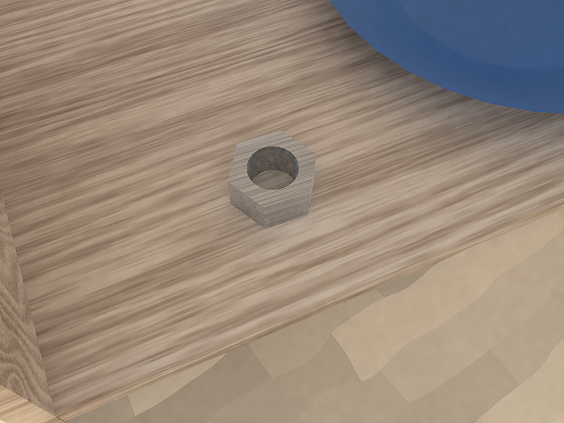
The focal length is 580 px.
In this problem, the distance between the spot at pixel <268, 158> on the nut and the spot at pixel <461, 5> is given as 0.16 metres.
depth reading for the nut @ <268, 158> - 0.283 metres
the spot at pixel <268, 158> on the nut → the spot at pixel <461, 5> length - 0.16 metres
